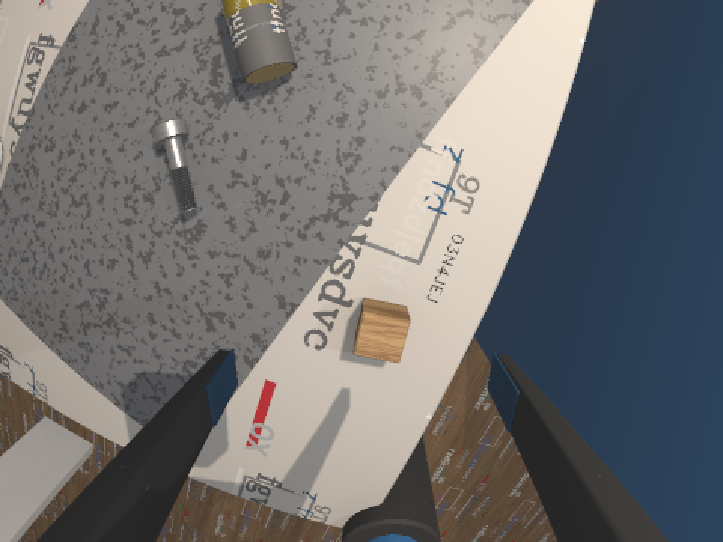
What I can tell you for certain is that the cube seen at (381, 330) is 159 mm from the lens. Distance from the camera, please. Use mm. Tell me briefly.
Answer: The range from the camera to the cube seen at (381, 330) is 159 mm.
